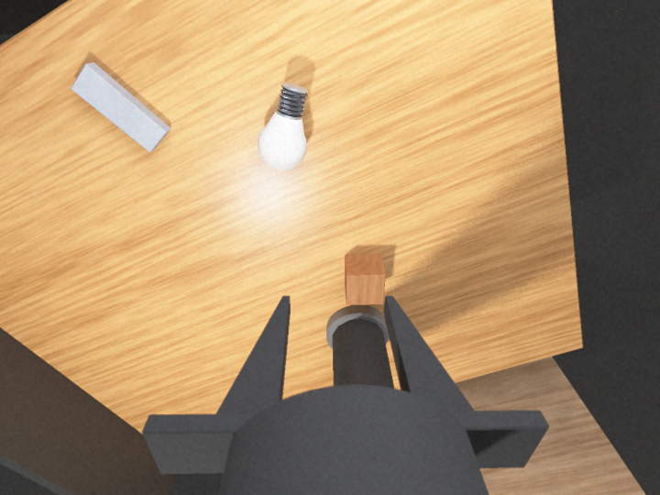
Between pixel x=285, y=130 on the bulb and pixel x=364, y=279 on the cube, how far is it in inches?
7.4 in

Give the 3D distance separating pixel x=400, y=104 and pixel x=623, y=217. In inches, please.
52.6 in

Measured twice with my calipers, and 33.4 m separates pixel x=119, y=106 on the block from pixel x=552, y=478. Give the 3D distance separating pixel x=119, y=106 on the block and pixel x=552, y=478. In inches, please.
It looks closer to 33.4 in, so I'd double-check that 33.4 m.

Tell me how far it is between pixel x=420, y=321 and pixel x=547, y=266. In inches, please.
7.2 in

